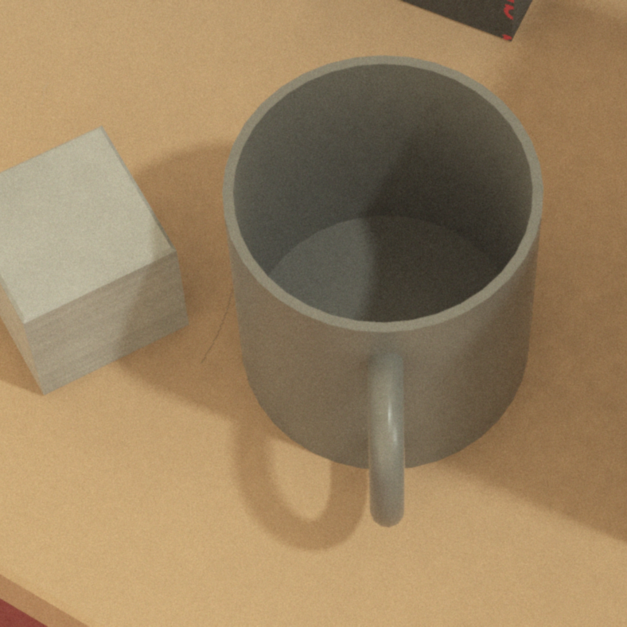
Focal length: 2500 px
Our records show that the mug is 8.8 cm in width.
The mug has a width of 8.8 cm.
